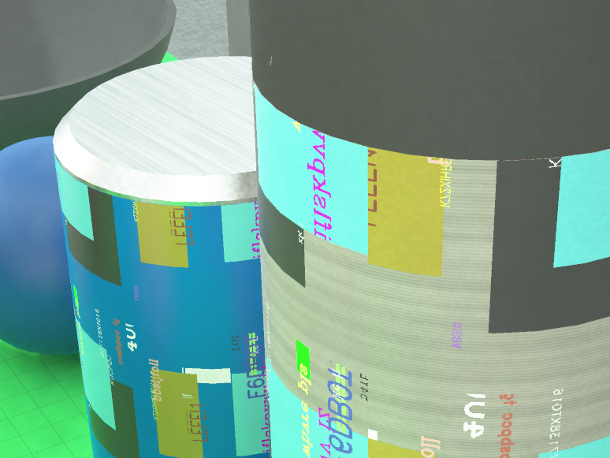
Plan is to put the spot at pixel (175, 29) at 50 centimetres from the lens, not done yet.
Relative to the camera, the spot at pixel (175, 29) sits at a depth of 291 centimetres.
